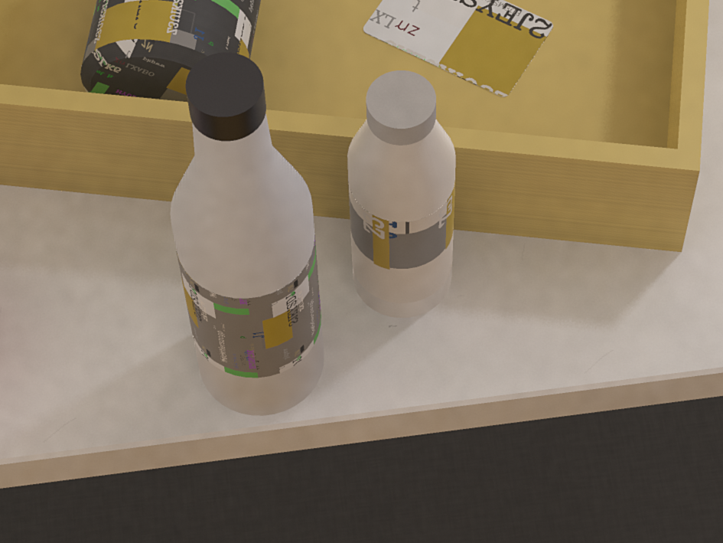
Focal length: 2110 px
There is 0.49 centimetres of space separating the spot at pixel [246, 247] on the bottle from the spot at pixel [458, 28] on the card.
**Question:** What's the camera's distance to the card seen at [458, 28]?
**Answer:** 110.1 centimetres

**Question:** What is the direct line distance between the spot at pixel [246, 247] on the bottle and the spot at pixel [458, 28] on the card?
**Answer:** 0.49 centimetres can't be right. It looks like about 27.7 centimetres.

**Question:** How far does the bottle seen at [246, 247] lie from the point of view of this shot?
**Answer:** 87 centimetres

